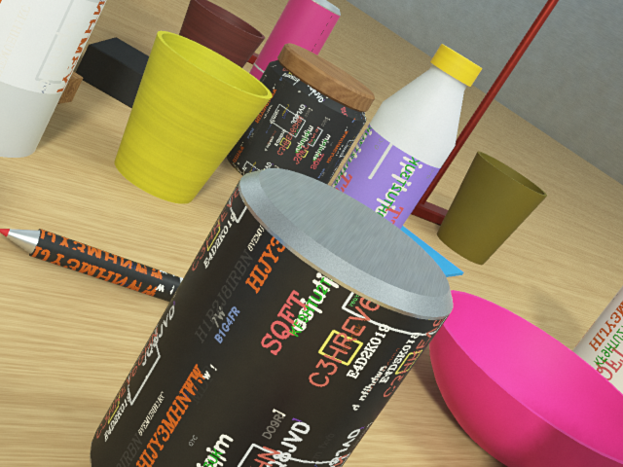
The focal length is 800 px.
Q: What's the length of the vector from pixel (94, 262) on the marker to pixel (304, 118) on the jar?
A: About 10.9 inches
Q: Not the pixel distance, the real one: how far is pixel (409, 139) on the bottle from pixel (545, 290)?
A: About 16.5 inches
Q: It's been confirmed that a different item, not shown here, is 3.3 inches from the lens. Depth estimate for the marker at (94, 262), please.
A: About 14 inches
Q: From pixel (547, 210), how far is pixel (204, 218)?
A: About 41 inches
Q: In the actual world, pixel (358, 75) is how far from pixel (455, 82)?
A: About 48.1 inches
